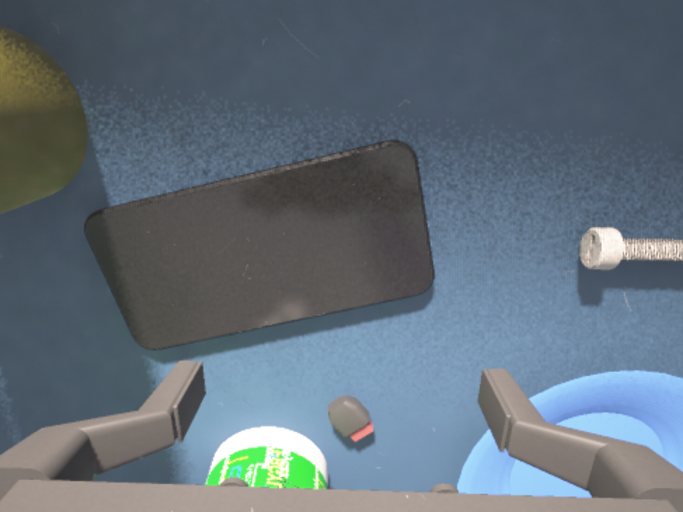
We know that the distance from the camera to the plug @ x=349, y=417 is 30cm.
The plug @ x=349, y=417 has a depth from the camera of 30cm.
